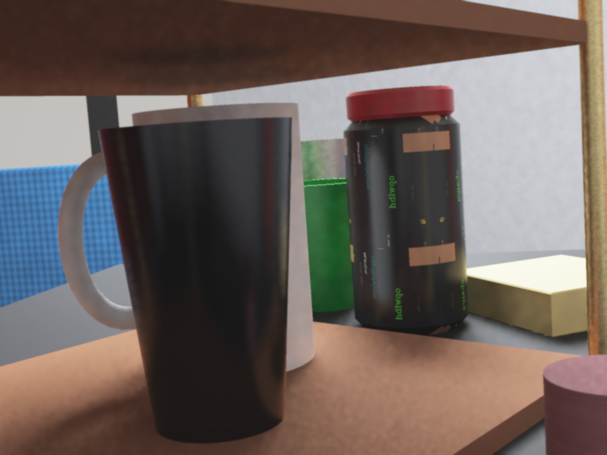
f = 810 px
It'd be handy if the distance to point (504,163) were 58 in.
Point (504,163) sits 169.1 in from the camera.
